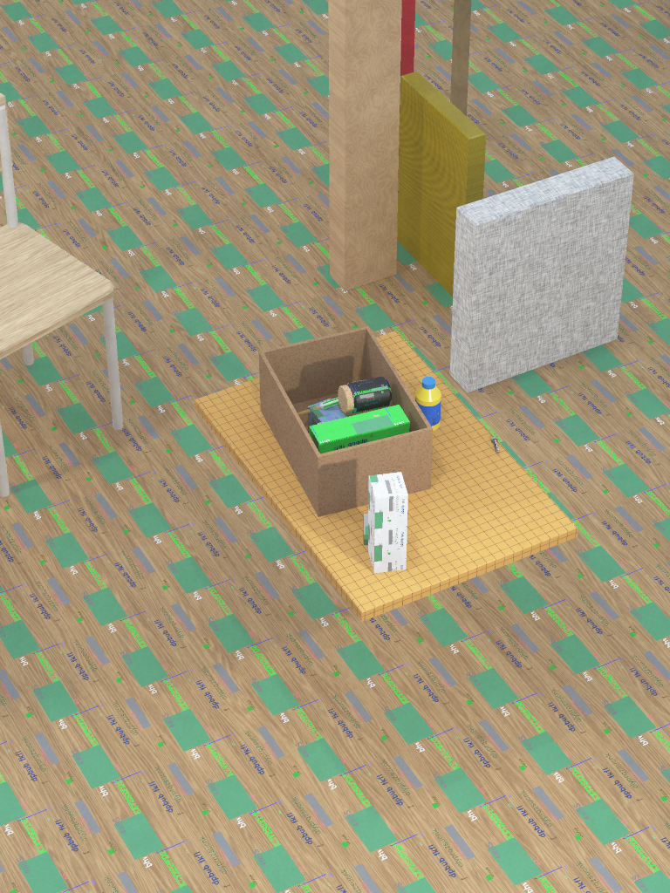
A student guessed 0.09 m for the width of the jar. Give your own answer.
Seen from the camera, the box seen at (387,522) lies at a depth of 4.63 m.
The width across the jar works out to 0.07 m.
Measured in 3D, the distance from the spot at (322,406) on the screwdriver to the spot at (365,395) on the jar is 0.12 m.
